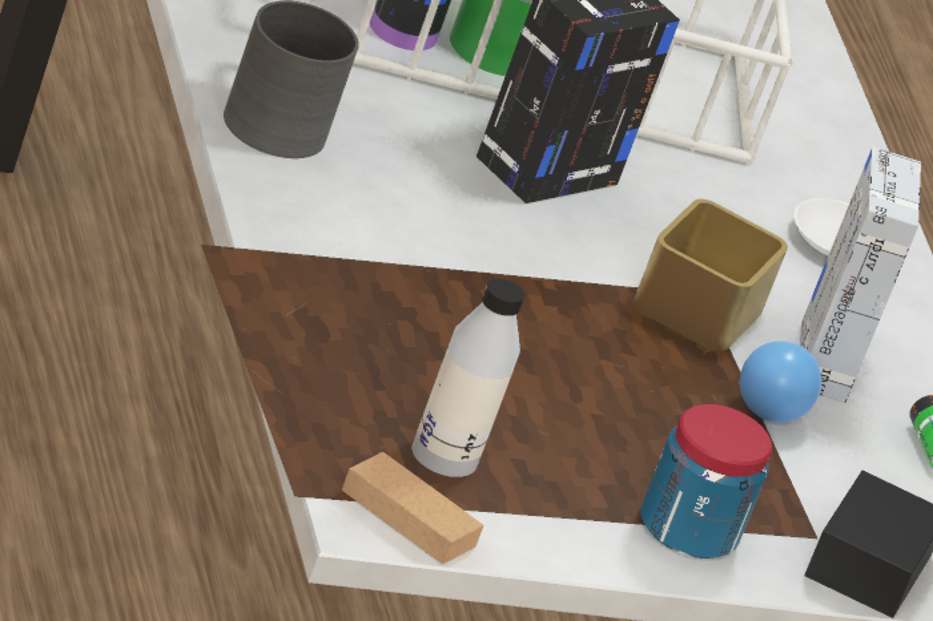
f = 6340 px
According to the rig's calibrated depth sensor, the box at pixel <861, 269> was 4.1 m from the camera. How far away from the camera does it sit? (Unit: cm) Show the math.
Distance ≈ 410.0 cm (from the question)
No estimate is needed, so the answer is 410.0 cm.
